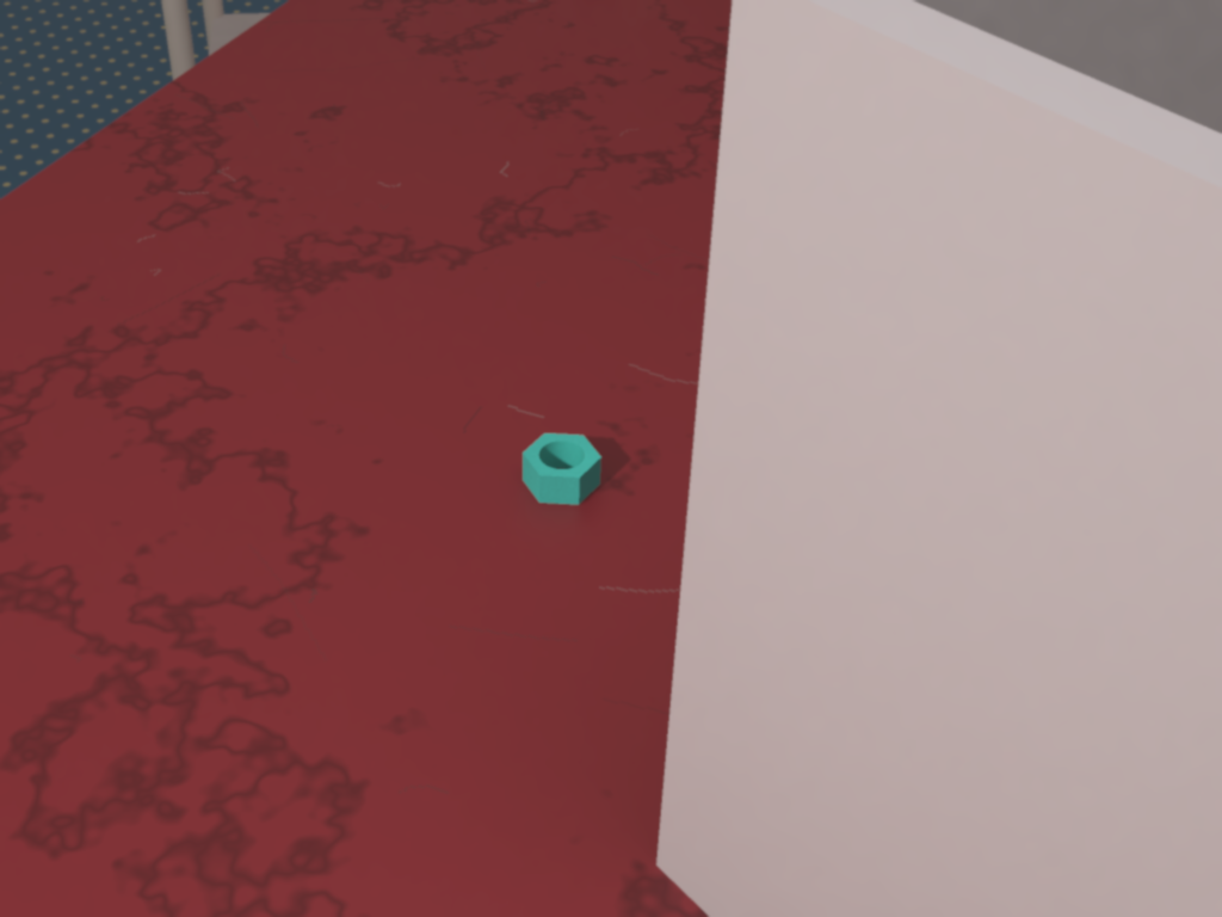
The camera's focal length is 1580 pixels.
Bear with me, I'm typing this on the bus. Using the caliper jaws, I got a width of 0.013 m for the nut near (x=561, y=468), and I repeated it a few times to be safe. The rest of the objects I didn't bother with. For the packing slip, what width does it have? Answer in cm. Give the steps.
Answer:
Real size ≈ 1.3 cm (as stated)
No estimate is needed, so the answer is 1.3 cm.
